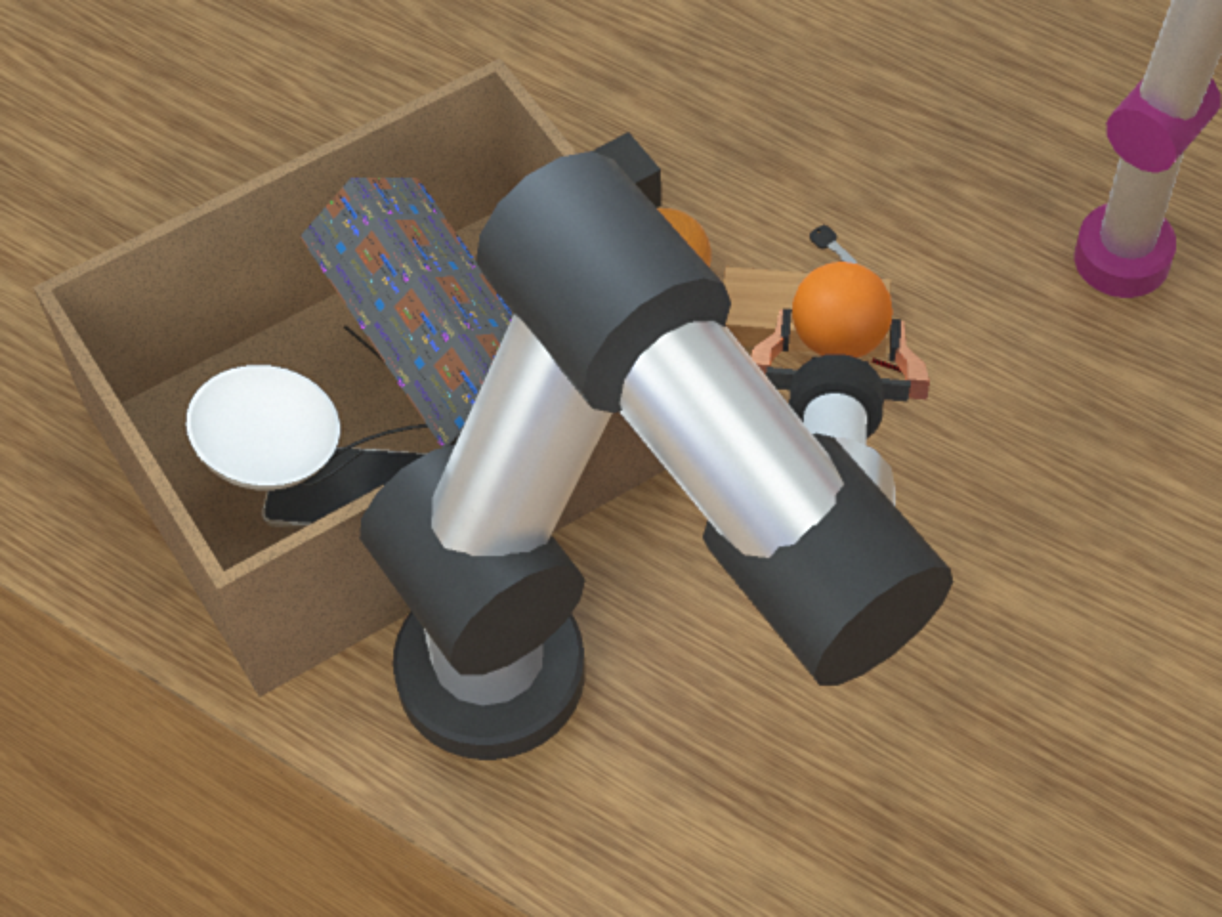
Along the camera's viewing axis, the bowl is 1.65 meters out.
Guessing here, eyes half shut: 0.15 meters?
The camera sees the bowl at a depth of 1.65 meters.
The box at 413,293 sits 1.54 meters from the camera.
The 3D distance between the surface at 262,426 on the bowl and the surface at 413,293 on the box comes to 0.19 meters.
